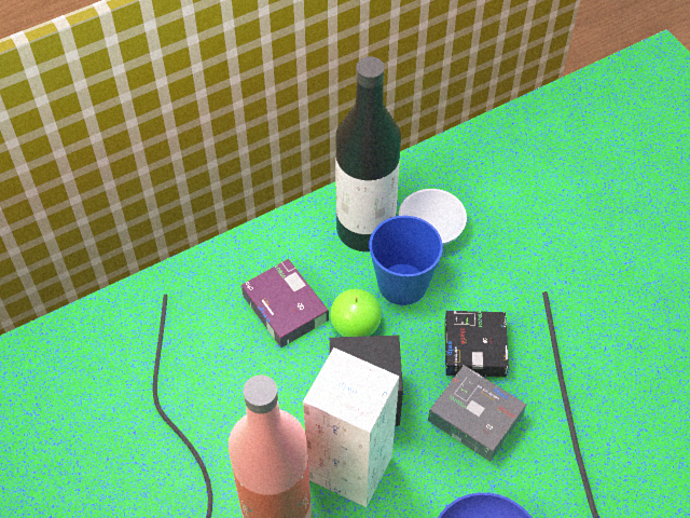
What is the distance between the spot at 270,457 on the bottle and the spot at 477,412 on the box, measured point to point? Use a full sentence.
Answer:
Taking depth into account, the spot at 270,457 on the bottle and the spot at 477,412 on the box are 31.6 cm apart.
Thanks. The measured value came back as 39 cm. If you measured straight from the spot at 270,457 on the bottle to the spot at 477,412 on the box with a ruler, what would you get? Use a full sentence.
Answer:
A string stretched from the spot at 270,457 on the bottle to the spot at 477,412 on the box would measure 39 cm.
